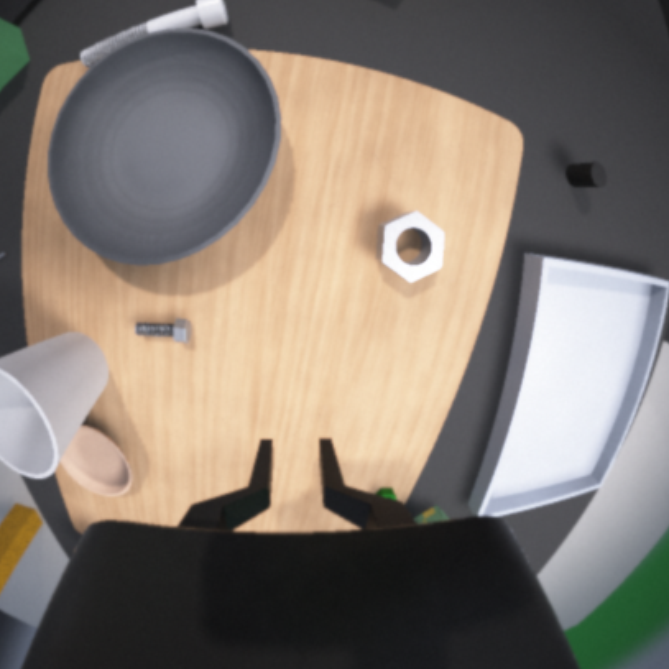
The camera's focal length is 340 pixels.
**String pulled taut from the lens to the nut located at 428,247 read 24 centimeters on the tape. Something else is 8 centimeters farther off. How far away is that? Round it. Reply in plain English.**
It works out to 32 centimeters.

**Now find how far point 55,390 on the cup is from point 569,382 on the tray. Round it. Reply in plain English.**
Straight line: 46 centimeters.

